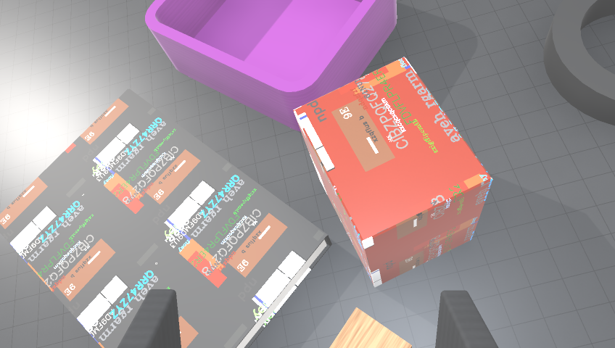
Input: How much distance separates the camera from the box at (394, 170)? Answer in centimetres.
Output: ~22.9 cm
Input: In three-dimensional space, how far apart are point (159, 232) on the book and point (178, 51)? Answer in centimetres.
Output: ~13.1 cm
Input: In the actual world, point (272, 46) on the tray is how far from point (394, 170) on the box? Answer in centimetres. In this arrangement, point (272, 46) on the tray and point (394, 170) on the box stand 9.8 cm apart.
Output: 9.8 cm
